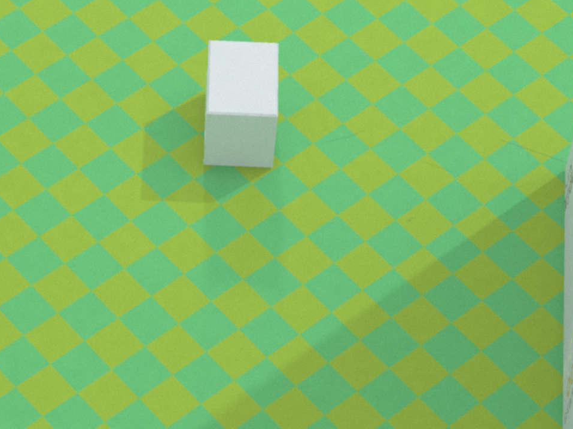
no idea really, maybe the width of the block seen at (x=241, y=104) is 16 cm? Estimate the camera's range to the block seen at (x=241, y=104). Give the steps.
Real size ≈ 3.3 cm
Edge pixels: (206, 102), (277, 105)
Size in pixels = √((277 - 206)² + (105 - 102)²) = 71 px
Focal length ≈ 2370 px
Depth = focal length × real size / size in pixels = 2370 × 3.3 / 71 = 110.2 cm
